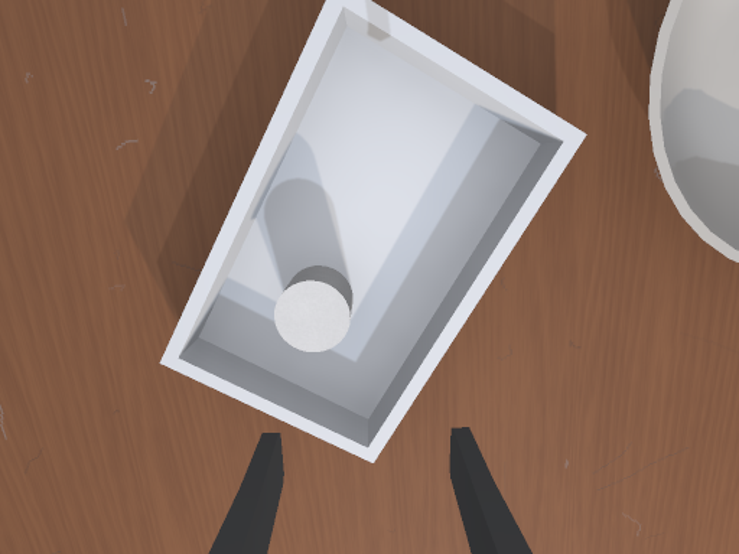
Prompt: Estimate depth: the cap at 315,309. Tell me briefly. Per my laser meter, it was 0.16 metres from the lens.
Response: Based on your figure, 0.16 metres.

